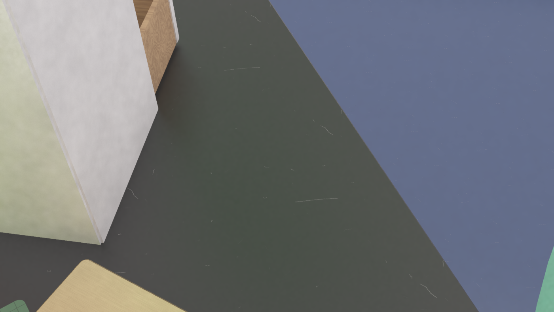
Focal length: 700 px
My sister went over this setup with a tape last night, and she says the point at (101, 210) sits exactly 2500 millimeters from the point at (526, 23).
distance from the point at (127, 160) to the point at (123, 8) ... 231 millimeters
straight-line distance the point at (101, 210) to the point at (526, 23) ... 2500 millimeters
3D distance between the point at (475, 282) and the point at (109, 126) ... 1527 millimeters
